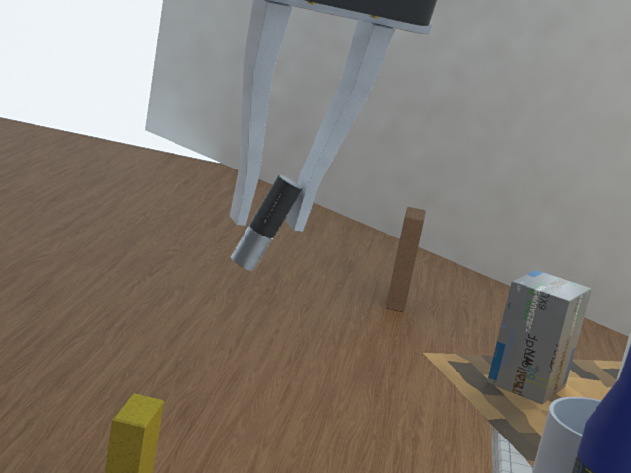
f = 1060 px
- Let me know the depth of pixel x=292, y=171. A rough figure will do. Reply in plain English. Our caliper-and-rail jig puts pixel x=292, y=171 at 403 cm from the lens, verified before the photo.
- It's 403 cm away.
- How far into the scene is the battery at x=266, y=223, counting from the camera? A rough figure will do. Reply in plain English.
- Depth: 41 cm.
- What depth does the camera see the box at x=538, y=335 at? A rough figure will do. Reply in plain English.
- 87 cm from the camera.
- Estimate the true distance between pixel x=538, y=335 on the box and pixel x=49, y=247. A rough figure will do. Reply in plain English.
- 226 cm
